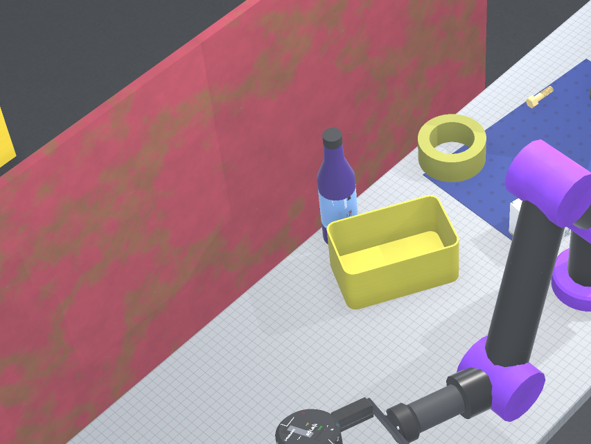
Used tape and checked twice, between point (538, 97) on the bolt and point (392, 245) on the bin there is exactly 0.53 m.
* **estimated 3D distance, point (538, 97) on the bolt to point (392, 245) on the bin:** 0.53 m
